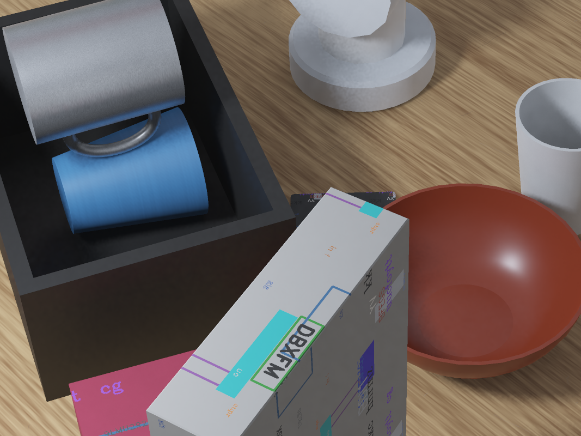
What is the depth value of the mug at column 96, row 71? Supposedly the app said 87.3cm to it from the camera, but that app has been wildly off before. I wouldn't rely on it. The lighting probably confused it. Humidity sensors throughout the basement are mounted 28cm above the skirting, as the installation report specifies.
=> 114.8cm
